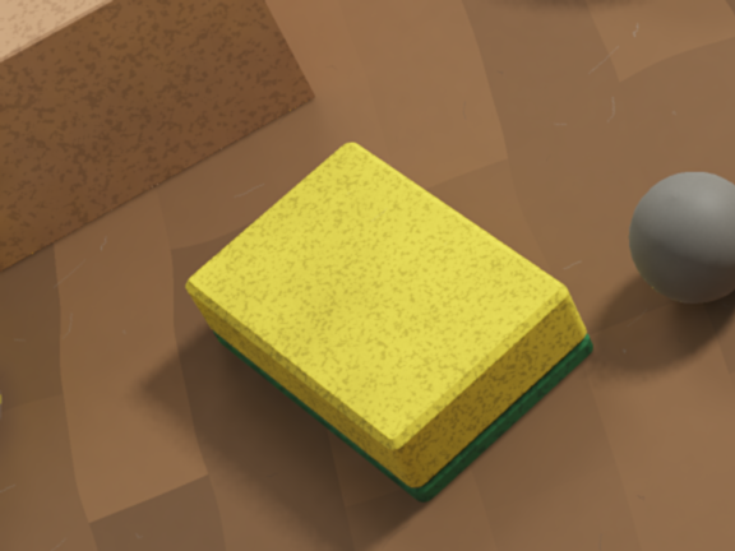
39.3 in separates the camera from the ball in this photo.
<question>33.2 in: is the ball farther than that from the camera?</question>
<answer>yes</answer>
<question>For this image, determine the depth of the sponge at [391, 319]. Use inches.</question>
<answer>40.3 in</answer>
